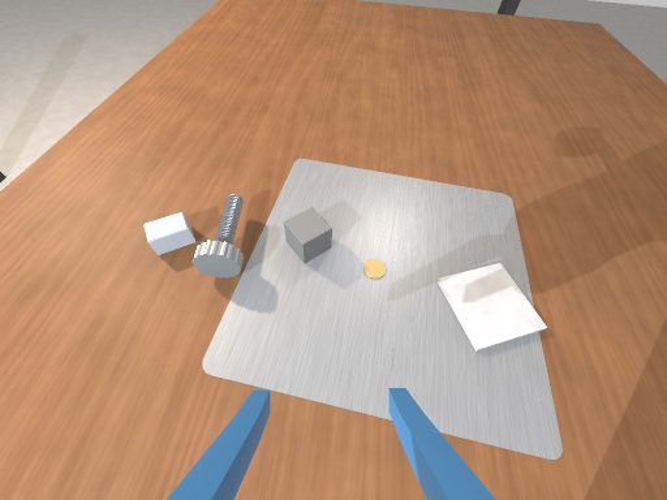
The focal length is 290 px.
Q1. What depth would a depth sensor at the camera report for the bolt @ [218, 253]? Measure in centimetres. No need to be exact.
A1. About 28 cm

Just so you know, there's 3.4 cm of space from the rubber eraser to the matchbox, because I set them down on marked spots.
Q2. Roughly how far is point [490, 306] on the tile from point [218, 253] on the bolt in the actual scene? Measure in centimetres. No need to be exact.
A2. About 29 cm

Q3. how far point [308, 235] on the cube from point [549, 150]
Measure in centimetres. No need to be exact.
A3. About 45 cm

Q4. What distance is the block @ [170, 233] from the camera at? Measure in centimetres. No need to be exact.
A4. About 32 cm

